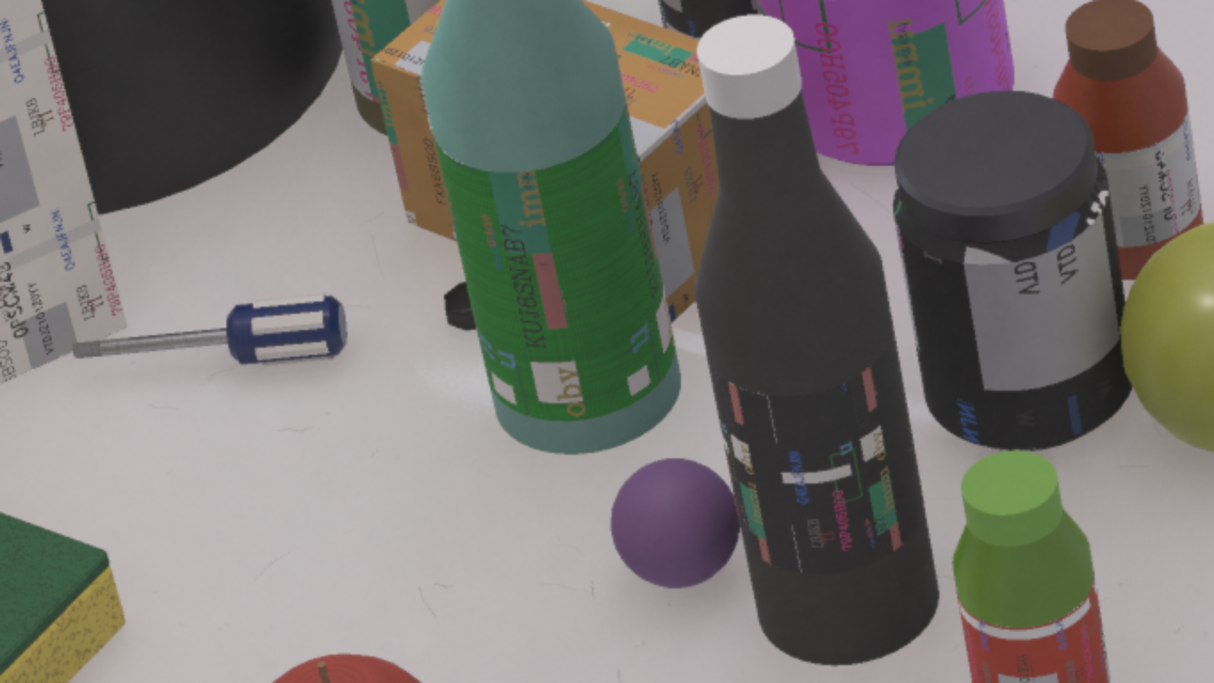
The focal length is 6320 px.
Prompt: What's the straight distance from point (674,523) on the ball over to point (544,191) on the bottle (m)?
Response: 0.12m.

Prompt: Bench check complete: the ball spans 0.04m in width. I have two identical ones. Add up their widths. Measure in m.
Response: 0.08m.

